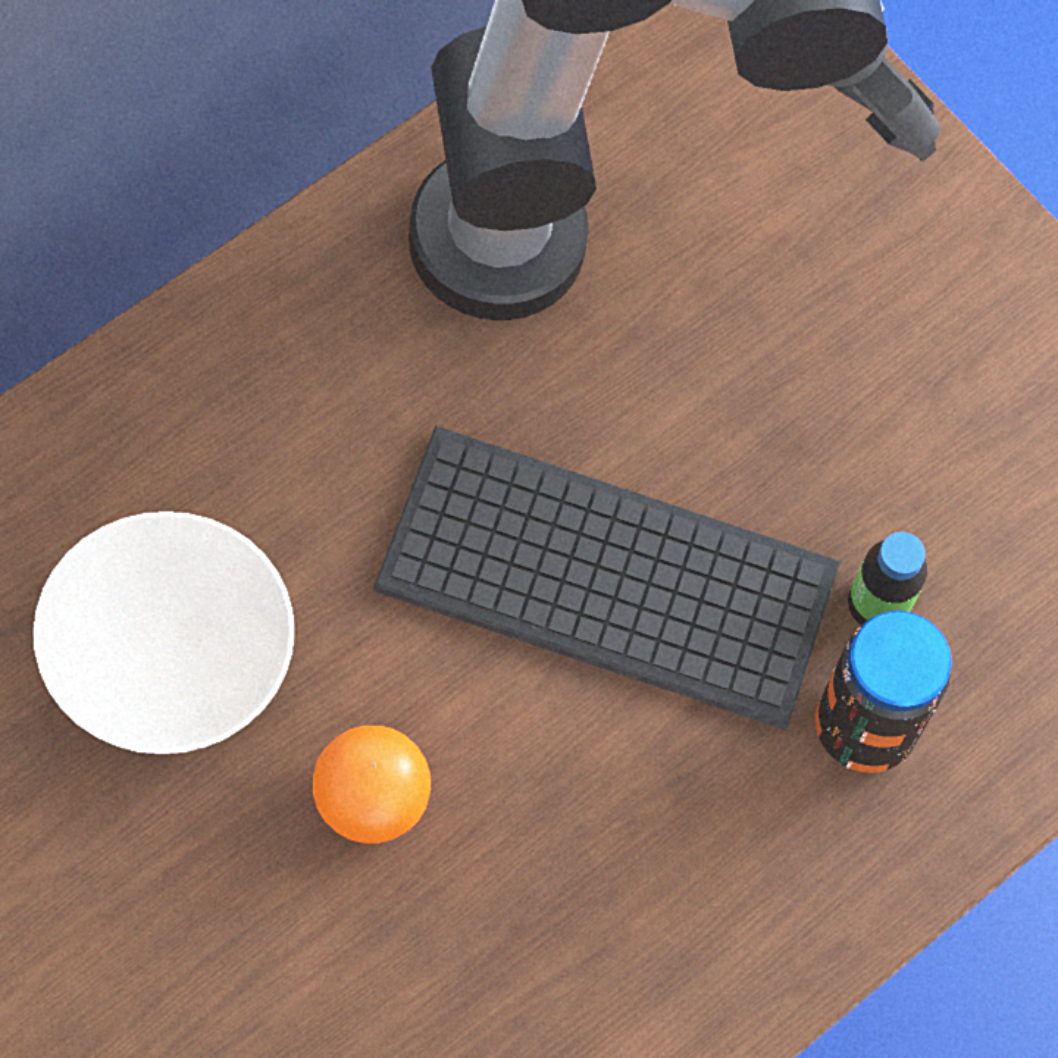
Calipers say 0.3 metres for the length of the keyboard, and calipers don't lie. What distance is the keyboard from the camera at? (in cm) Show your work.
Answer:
True size = 30.0 cm (from the question)
Edge pixels: (405, 508), (813, 645)
Size in pixels = √((813 - 405)² + (645 - 508)²) = 430 px
Focal length ≈ 3180 px
Depth = focal length · true size / size in pixels = 3180 · 30.0 / 430 = 221.9 cm
